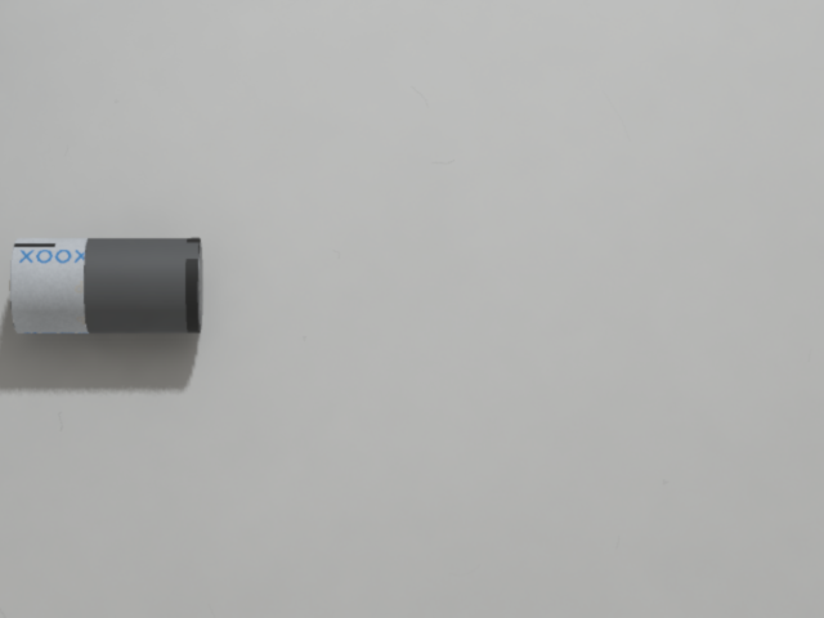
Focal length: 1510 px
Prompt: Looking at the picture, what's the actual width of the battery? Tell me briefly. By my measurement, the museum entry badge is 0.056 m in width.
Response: The true width of the battery is 0.025 m.

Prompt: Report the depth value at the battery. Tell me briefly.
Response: The depth of the battery is 0.399 m.

